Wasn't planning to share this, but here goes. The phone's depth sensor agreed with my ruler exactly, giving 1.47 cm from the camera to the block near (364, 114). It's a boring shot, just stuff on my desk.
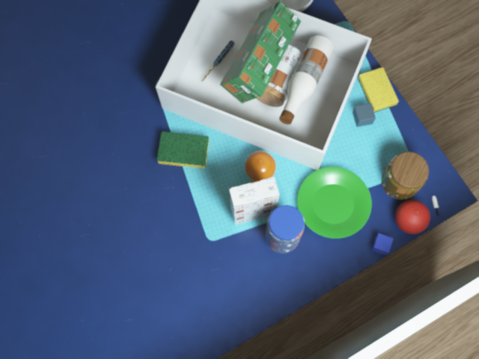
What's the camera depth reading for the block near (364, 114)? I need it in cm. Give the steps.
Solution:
1.47 cm can't be right, so I'll go by the picture.
Actual size ≈ 4.8 cm
Edge pixels: (353, 117), (374, 112)
Apparent size = sqrt((374 - 353)^2 + (117 - 112)^2) = 22 px
Focal length ≈ 630 px
Distance from the camera = focal length * actual size / apparent size = 630 * 4.8 / 22 = 137.5 cm
